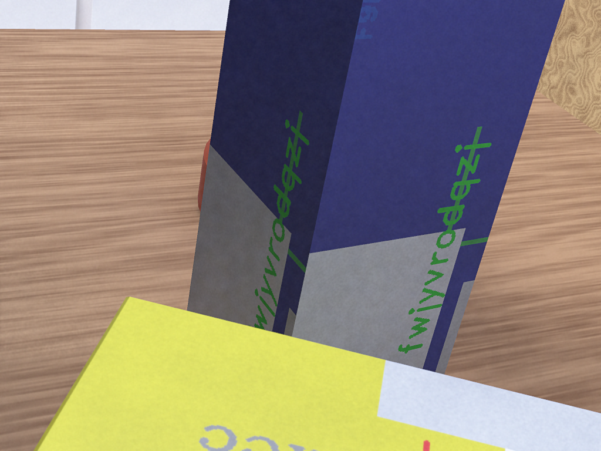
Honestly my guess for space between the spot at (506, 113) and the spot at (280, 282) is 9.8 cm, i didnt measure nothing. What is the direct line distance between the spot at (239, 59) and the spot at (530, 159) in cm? 37.5 cm
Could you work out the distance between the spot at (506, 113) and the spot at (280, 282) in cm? 8.2 cm
